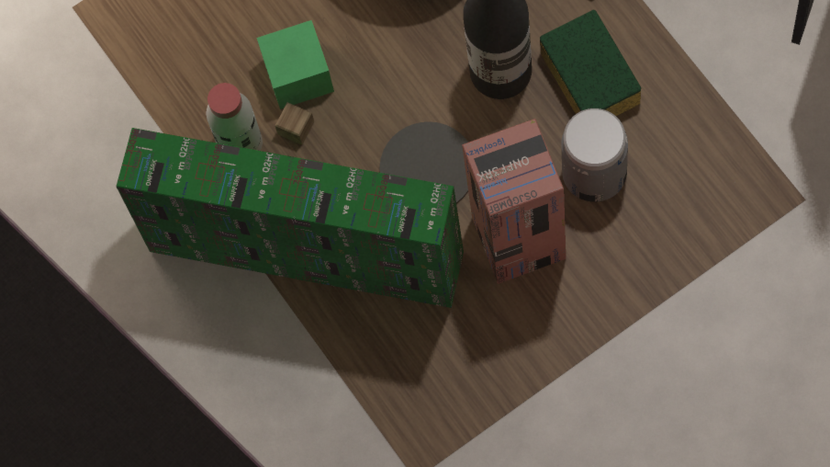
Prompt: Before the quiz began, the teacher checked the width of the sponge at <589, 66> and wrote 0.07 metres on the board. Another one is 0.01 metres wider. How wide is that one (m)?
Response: 0.08 metres.

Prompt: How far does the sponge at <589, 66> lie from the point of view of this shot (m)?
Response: 2.59 metres.

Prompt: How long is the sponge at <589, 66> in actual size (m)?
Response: 0.11 metres.

